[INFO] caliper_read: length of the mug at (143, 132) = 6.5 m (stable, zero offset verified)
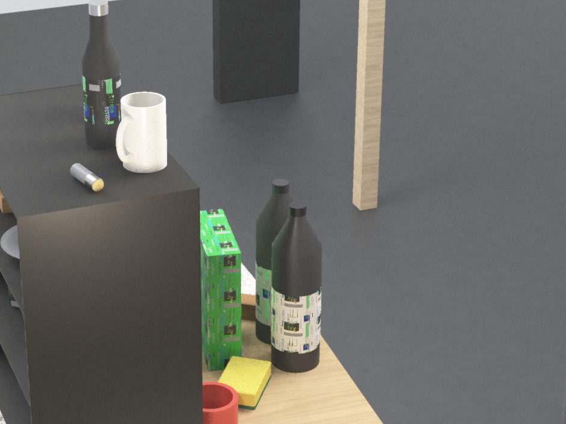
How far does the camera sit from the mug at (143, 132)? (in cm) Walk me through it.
6.5 m can't be right, so I'll go by the picture.
True size ~ 12.5 cm
Opposite edges: (141, 92), (141, 172)
Apparent size = 172 - 92 = 80 px
Focal length ~ 1470 px
Depth = focal length * true size / apparent size = 1470 * 12.5 / 80 = 229.7 cm
